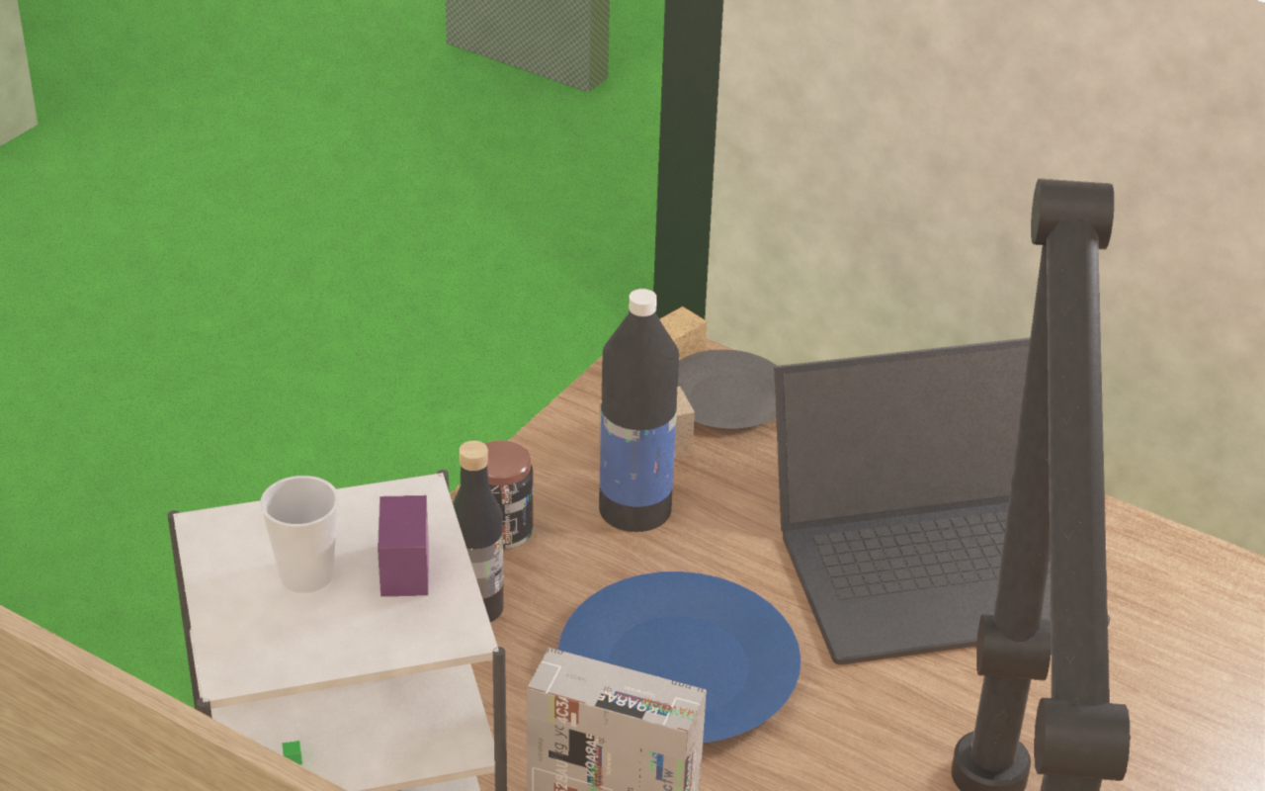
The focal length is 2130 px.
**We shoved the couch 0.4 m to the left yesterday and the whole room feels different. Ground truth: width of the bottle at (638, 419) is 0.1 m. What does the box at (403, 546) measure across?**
0.05 m.

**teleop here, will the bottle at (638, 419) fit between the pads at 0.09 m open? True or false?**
False.

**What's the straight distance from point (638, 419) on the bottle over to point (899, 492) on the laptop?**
0.4 m.

